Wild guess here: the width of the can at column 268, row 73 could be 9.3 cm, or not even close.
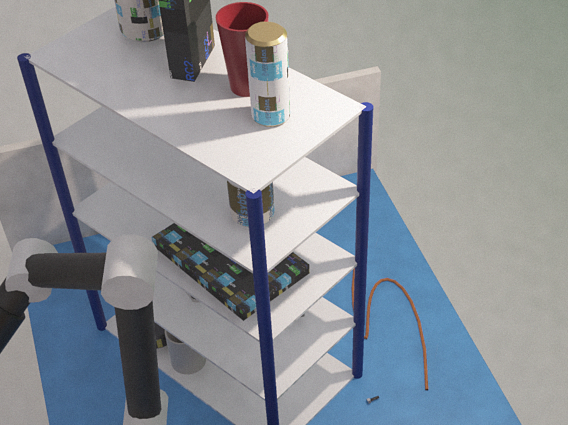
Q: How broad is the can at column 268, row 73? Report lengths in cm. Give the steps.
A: Distance from the camera ≈ 121.0 cm
Opposite edges: (248, 75), (288, 72)
Span in the image = √((288 − 248)² + (75 − 72)²) = 40 px
Focal length ≈ 940 px
True span = distance from the camera × span in the image / focal length = 121.0 × 40 / 940 = 5.1 cm
